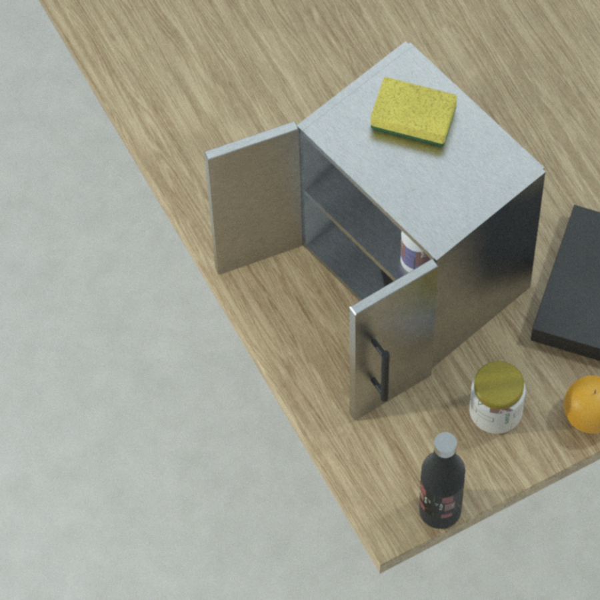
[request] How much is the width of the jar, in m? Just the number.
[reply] 0.08
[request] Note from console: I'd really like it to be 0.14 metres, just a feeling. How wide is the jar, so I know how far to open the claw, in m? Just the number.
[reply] 0.08
